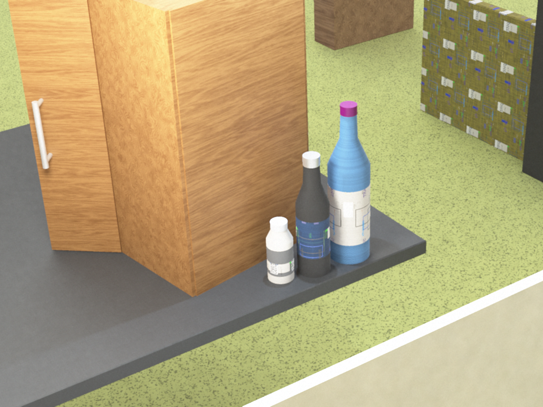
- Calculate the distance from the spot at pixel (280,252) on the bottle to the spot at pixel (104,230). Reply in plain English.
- Straight-line distance, the spot at pixel (280,252) on the bottle to the spot at pixel (104,230): 0.35 m.
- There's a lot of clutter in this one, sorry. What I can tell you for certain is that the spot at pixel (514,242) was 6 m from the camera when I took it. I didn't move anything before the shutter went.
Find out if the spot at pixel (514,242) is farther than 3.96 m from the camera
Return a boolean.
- true
